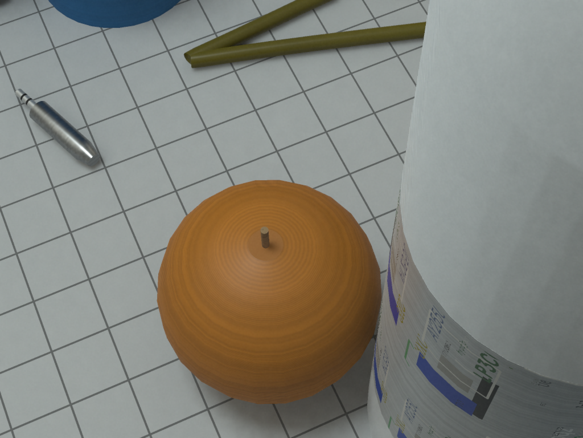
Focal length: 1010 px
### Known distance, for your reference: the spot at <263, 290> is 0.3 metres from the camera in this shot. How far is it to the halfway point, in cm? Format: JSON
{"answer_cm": 15}

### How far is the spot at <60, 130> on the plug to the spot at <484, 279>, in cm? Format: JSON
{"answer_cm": 24.9}

